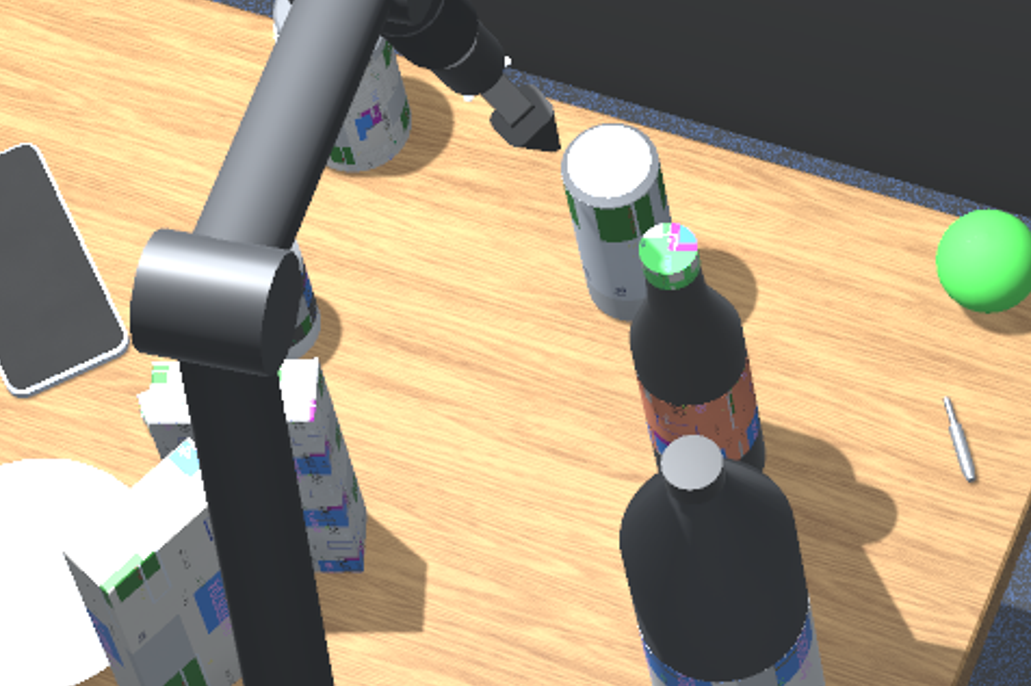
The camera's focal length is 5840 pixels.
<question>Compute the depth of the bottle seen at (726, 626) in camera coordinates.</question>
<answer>I'd estimate 2.89 m.</answer>
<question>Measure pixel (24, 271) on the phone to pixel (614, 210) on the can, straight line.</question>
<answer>Just about 0.37 m.</answer>
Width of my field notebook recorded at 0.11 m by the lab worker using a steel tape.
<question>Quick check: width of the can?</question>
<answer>Roughly 0.05 m.</answer>
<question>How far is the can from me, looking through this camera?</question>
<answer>I'd estimate 3.13 m.</answer>
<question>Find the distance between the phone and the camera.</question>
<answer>Depth: 3.31 m.</answer>
